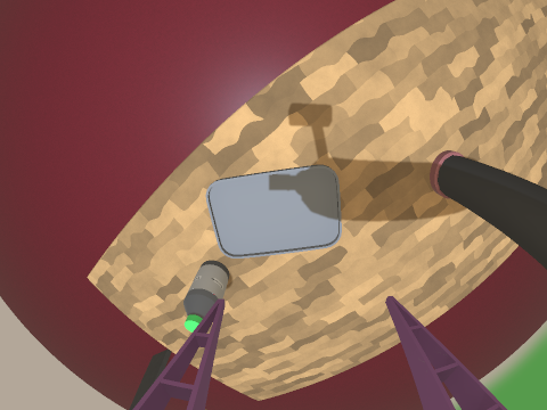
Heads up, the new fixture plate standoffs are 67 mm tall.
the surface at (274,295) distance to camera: 474 mm
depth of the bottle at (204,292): 361 mm
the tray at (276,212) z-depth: 407 mm
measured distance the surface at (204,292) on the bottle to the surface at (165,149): 906 mm
